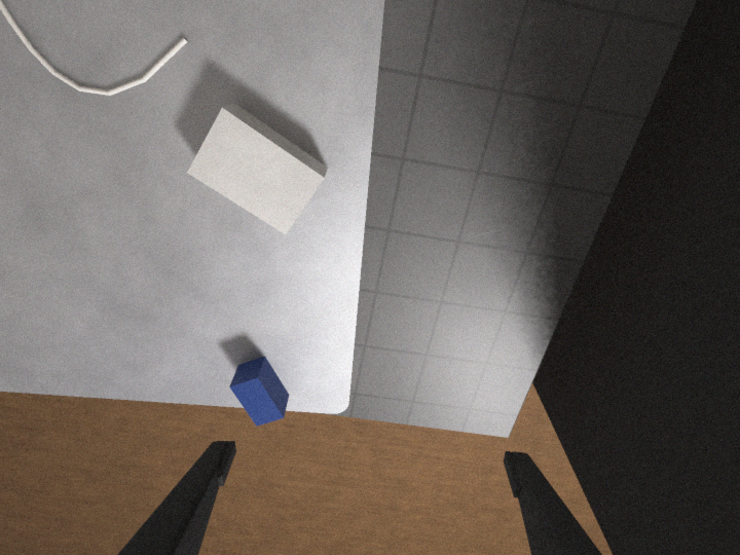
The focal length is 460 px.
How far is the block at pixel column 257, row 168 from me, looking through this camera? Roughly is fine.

0.31 m

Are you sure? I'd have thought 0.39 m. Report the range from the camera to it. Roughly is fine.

0.31 m

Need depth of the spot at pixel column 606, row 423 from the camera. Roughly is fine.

0.42 m

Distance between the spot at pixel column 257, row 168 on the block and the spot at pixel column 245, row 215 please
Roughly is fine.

0.06 m

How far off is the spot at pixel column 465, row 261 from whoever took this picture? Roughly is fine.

0.38 m

